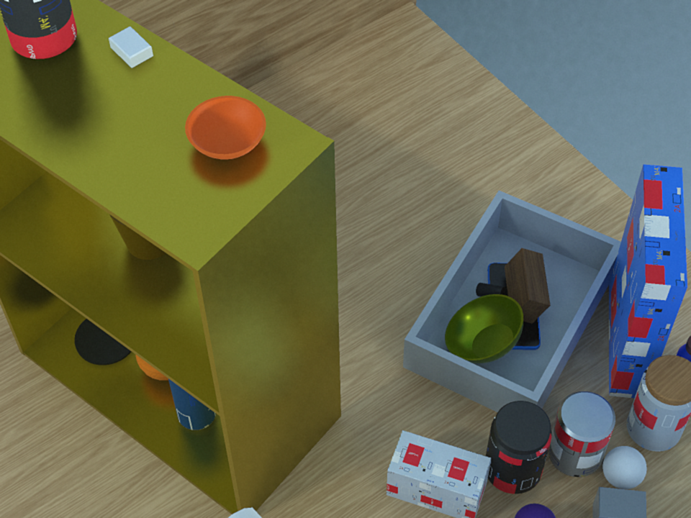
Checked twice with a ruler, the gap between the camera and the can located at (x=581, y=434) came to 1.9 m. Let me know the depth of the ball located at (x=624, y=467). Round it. 1.9 m
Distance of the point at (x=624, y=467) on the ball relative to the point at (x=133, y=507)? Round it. 0.8 m
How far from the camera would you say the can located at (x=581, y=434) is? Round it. 1.9 m
